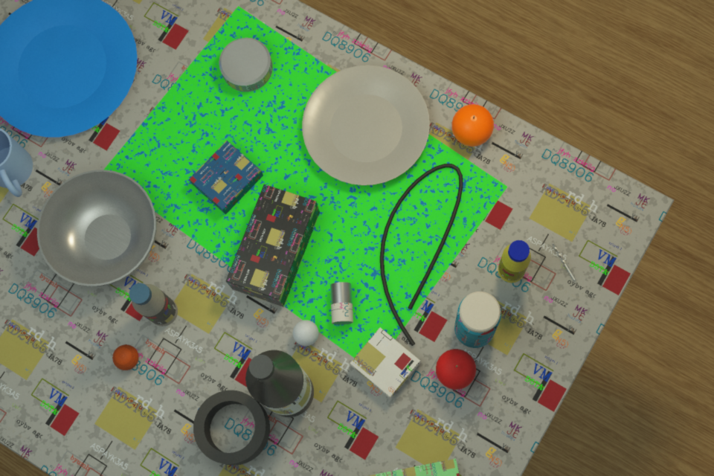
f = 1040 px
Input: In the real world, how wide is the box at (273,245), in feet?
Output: 0.3
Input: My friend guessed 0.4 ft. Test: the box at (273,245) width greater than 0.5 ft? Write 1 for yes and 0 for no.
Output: 0
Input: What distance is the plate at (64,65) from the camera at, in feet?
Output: 5.7
